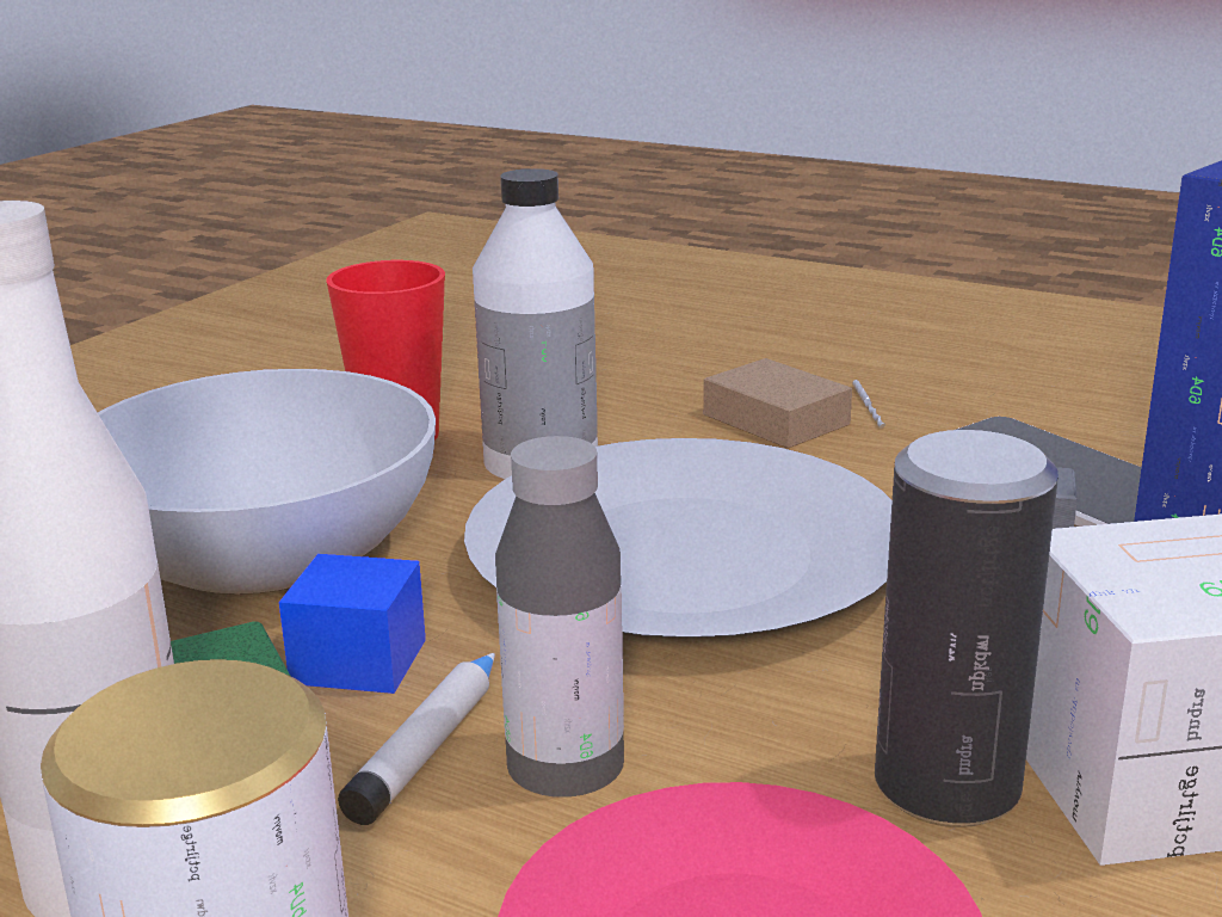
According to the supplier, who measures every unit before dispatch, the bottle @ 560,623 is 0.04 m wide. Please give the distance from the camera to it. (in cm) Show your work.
True size ≈ 4.0 cm (as stated)
Edge pixels: (499, 618), (621, 614)
Size in pixels = sqrt((621 - 499)^2 + (618 - 614)^2) = 122 px
Focal length ≈ 1460 px
Depth = focal length * true size / size in pixels = 1460 * 4.0 / 122 = 47.9 cm
